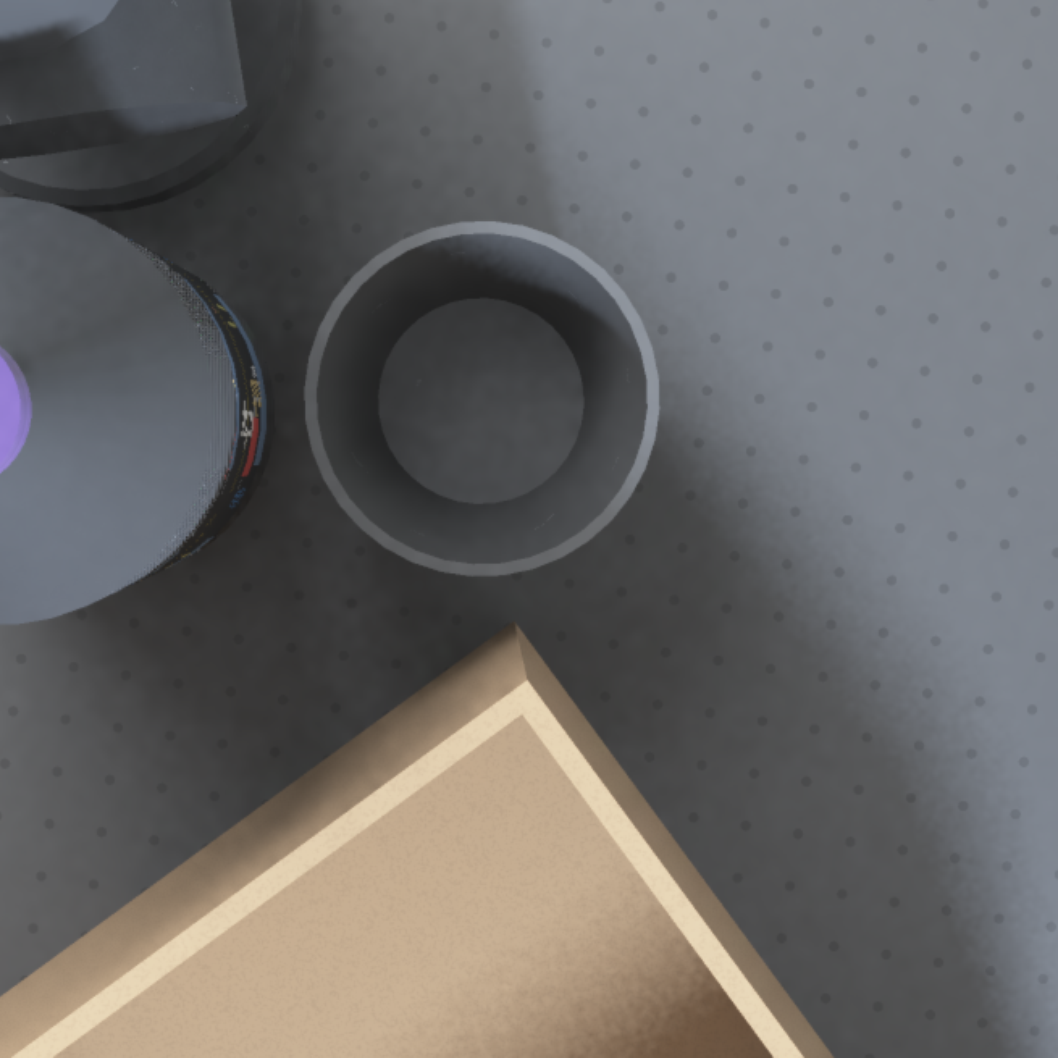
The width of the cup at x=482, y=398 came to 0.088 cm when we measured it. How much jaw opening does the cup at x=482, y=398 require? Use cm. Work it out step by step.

0.088 cm can't be right, so I'll go by the picture.
Depth ≈ 86.6 cm
Endpoints: (306, 398), (658, 398)
Apparent span = 658 - 306 = 352 px
Focal length ≈ 3480 px
Real span = depth · apparent span / focal length = 86.6 · 352 / 3480 = 8.8 cm
